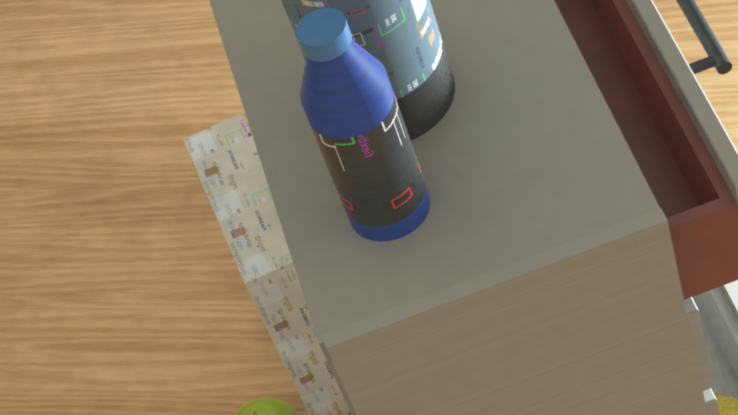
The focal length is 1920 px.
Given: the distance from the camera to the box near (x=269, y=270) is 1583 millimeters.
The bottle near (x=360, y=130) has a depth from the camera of 1130 millimeters.
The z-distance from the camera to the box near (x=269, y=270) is 1583 millimeters.
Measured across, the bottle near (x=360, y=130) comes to 52 millimeters.
